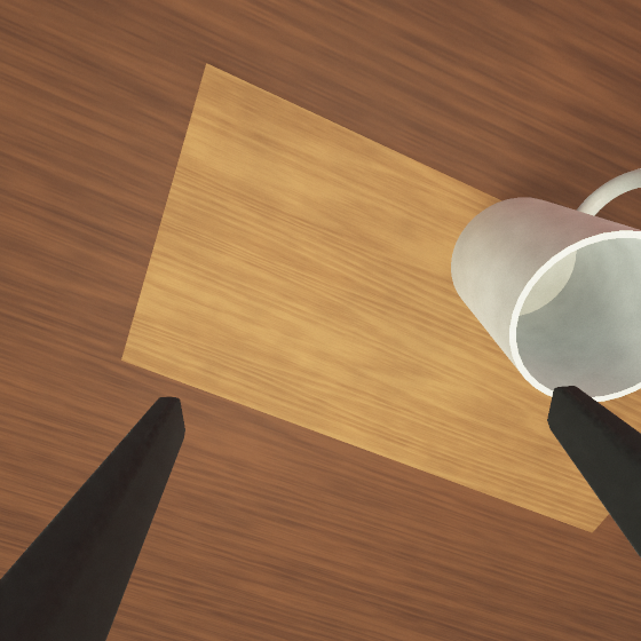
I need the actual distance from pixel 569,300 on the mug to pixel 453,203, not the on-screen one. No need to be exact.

~4 inches

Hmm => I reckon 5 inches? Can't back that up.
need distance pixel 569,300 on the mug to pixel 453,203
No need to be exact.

~4 inches

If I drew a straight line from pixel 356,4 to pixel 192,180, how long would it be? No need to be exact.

~5 inches

